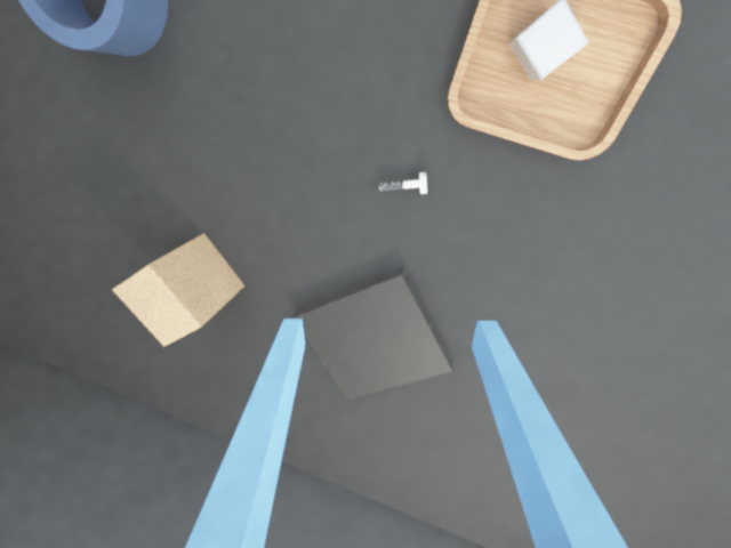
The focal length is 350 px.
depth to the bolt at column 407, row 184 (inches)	12.6
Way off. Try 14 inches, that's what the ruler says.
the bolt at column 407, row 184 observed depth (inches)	14
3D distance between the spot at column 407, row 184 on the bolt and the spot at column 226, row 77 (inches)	8.4
